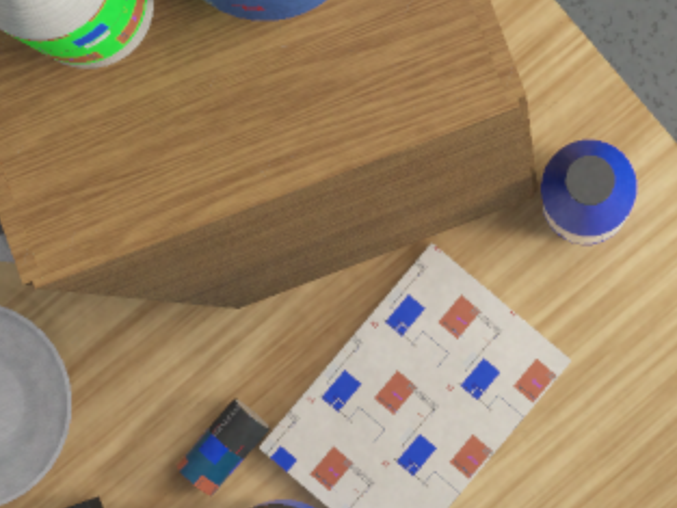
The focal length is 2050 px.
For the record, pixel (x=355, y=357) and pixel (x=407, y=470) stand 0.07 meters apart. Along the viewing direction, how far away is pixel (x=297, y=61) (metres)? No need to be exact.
0.73 meters
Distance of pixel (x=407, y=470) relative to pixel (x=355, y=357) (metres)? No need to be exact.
0.07 meters
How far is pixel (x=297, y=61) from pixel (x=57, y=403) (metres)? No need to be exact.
0.5 meters
